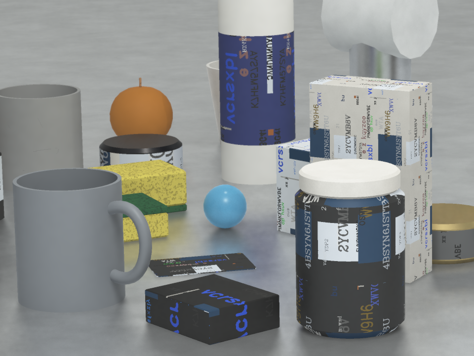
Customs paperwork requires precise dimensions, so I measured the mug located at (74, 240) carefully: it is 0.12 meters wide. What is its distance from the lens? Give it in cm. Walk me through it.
Physical size = 12.0 cm (from the question)
Opposite edges: (15, 242), (150, 236)
Size in the image = sqrt((150 - 15)**2 + (242 - 236)**2) = 135 px
Focal length ~ 2010 px
Distance from the camera = focal length * physical size / size in the image = 2010 * 12.0 / 135 = 178.7 cm
